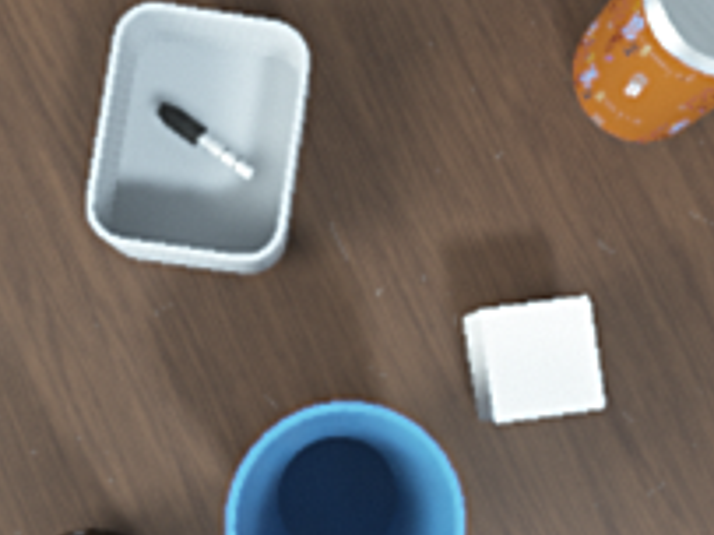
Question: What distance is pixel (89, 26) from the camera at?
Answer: 53.7 centimeters

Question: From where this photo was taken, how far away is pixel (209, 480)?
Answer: 51.7 centimeters

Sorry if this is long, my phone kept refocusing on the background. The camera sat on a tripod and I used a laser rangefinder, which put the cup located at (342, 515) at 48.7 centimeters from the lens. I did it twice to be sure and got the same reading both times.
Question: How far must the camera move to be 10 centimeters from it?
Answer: 38.7 centimeters

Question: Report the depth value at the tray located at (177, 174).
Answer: 50.1 centimeters

